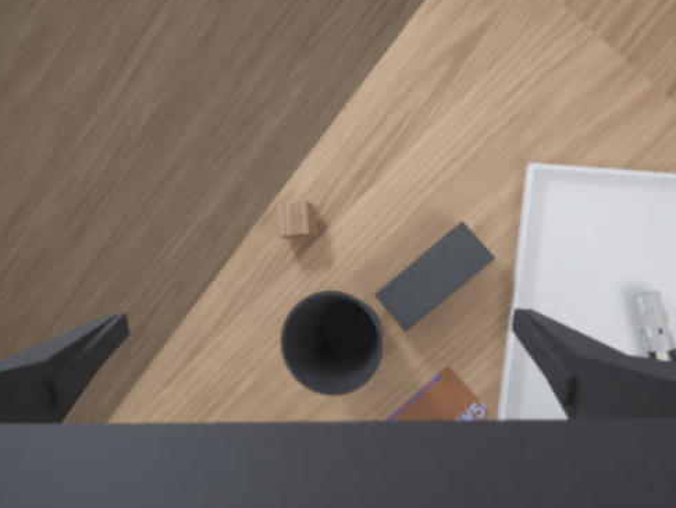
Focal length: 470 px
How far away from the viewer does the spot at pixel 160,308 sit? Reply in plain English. Seen from the camera, the spot at pixel 160,308 lies at a depth of 126.6 centimetres.
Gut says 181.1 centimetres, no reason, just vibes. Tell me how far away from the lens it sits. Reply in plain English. Seen from the camera, the spot at pixel 160,308 lies at a depth of 126.6 centimetres.
